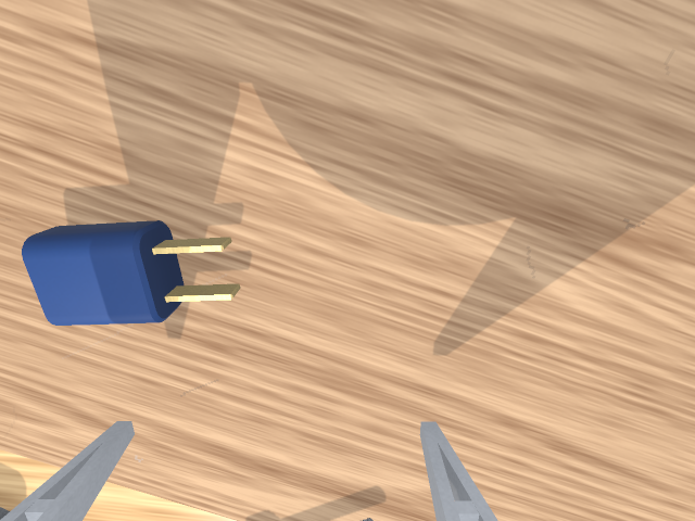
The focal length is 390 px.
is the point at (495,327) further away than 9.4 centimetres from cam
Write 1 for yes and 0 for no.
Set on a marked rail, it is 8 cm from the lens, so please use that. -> 0
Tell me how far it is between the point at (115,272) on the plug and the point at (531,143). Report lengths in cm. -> 7.5
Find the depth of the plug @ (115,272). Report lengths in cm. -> 6.7
